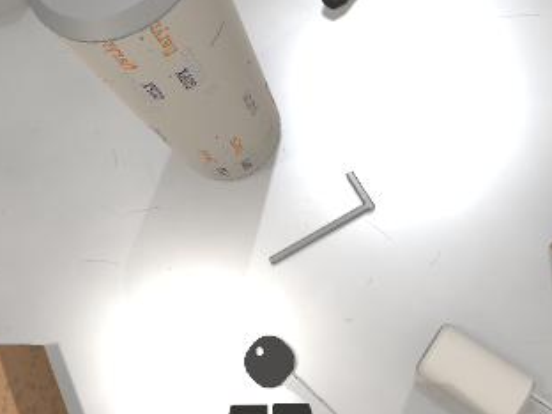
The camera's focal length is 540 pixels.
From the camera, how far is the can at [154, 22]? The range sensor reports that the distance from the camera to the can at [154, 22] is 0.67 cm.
Roughly 13.9 cm. The 0.67 cm figure must have the wrong number or unit.
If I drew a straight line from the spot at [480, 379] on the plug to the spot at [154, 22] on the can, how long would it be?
17.1 cm
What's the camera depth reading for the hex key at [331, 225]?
24.6 cm
